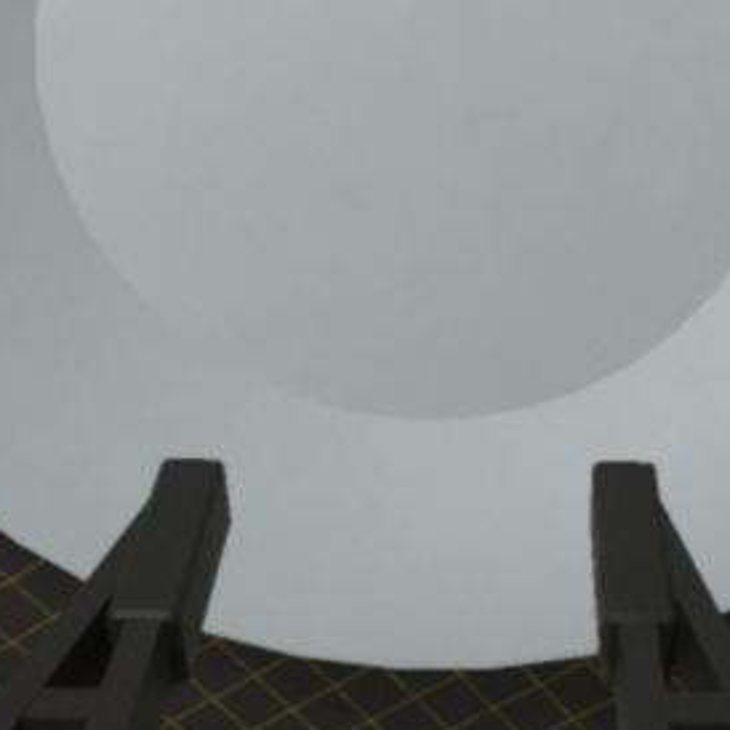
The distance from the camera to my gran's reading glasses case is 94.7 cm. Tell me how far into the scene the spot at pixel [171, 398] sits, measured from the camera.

28 cm

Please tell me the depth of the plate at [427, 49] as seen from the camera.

23.9 cm

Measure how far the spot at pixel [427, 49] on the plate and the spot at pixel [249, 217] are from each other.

4.7 cm

